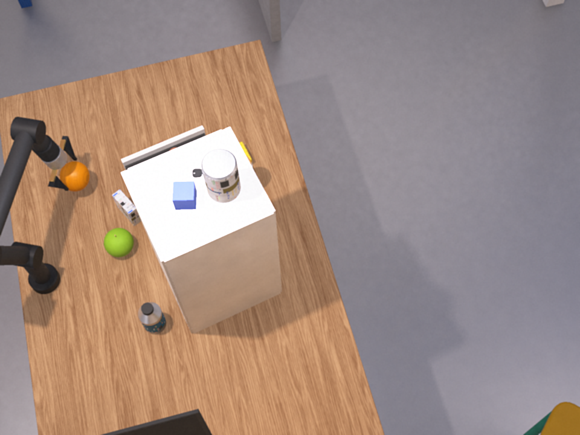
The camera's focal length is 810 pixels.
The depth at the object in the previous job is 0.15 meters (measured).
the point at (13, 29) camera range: 3.4 meters.
